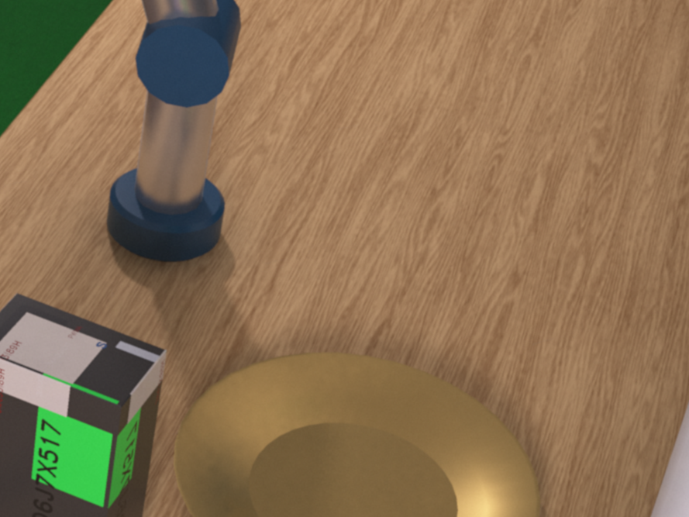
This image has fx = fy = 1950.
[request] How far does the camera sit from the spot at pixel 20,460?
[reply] 1.177m.
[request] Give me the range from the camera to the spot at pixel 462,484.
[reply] 1.362m.
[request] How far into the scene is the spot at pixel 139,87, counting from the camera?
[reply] 1.719m.
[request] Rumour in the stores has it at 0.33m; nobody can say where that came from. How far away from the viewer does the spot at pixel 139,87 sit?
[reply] 1.719m.
